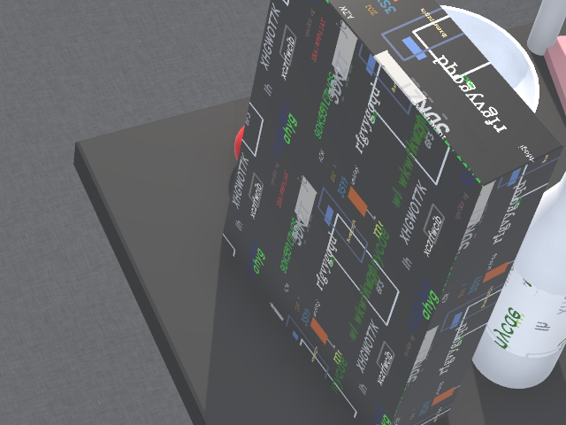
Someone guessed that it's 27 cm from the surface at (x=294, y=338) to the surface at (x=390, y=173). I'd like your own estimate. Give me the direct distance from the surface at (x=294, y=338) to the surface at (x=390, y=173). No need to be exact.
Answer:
Roughly 23 cm
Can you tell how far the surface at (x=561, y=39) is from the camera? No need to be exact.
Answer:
Roughly 142 cm
